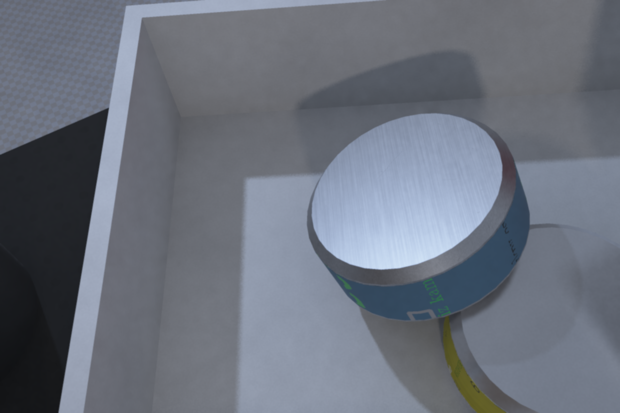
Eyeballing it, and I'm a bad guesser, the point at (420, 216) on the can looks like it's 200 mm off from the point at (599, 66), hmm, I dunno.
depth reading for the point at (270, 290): 311 mm
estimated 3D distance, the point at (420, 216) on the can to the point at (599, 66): 151 mm
